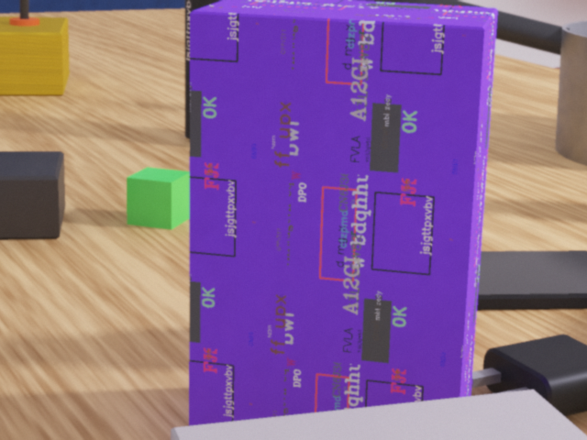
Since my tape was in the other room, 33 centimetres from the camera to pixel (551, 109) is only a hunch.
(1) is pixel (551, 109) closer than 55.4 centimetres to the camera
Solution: No
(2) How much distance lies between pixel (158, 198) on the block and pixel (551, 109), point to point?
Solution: Roughly 52.2 centimetres
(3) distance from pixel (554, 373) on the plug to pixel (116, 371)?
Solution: Roughly 18.4 centimetres
